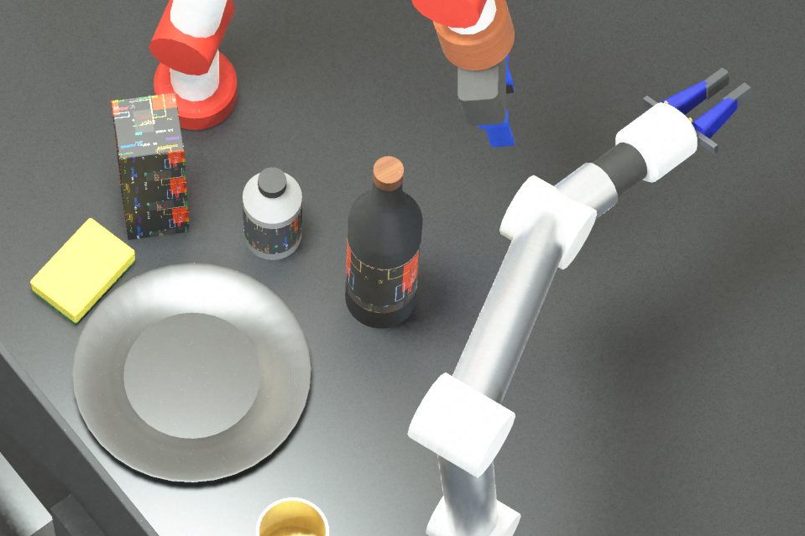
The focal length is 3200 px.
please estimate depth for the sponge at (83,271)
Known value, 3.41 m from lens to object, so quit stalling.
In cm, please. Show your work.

Depth = 341.0 cm, as given
So the depth is 341.0 cm.
